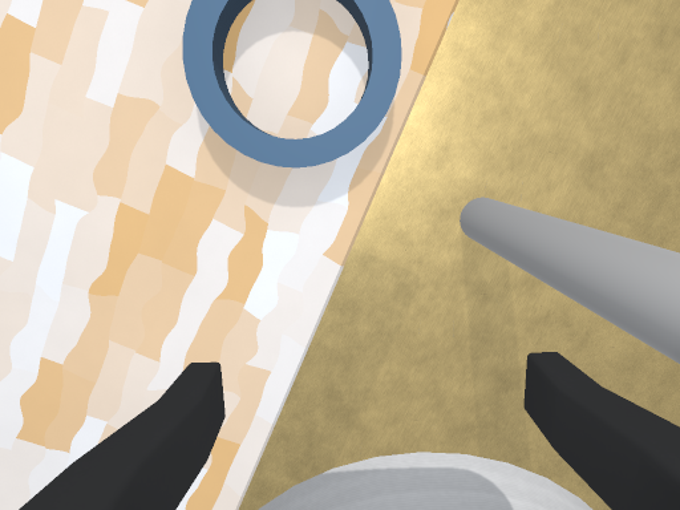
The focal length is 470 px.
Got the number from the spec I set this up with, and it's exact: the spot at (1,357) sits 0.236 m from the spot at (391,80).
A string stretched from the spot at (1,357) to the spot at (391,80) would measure 0.236 m.
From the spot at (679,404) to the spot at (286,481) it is 0.807 m.
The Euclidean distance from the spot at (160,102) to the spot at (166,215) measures 0.052 m.
